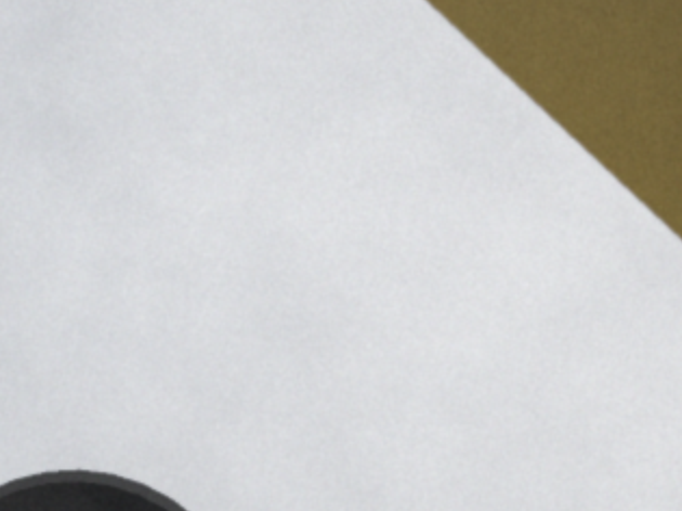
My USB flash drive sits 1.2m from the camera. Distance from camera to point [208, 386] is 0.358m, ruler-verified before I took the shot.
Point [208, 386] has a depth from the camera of 0.358m.
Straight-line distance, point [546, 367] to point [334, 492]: 0.102m.
